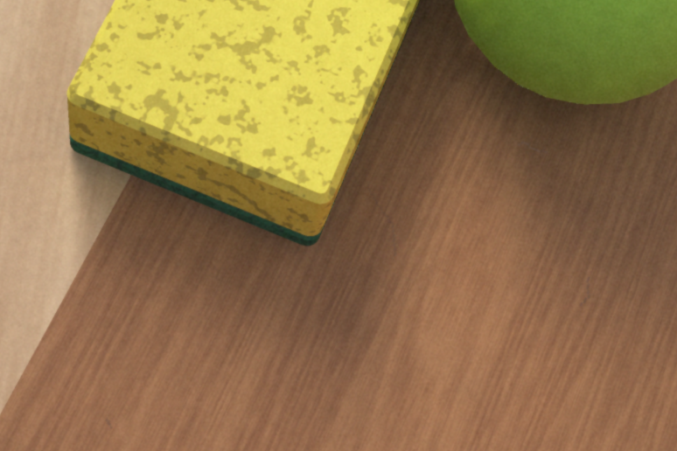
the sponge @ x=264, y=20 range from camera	39 centimeters
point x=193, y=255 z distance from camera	39 centimeters
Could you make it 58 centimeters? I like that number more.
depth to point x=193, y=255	39 centimeters
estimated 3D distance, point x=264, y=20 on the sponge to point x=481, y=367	11 centimeters
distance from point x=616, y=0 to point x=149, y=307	14 centimeters
